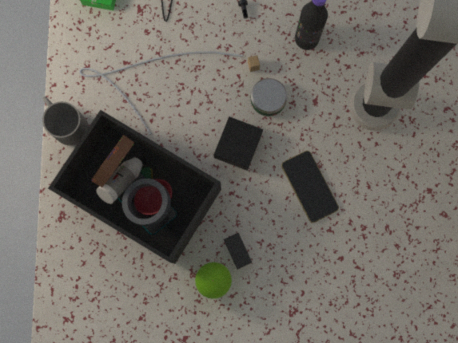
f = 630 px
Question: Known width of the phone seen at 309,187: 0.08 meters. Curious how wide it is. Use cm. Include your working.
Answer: True size = 8.0 cm (your figure)
So the width is 8.0 cm.
